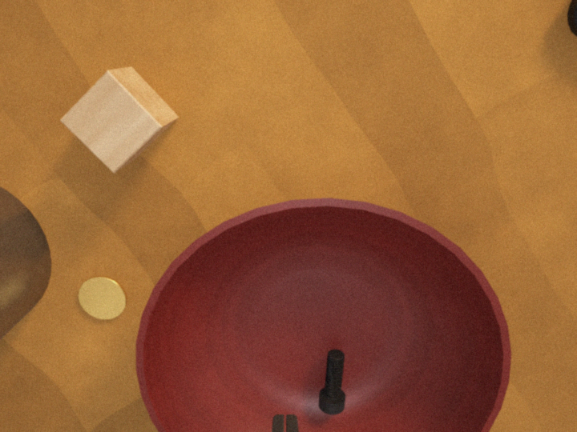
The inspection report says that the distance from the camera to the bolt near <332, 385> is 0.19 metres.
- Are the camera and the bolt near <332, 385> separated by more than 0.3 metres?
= no
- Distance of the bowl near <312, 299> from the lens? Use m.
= 0.19
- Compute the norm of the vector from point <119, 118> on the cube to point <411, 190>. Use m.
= 0.1
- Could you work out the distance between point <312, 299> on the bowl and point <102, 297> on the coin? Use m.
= 0.08
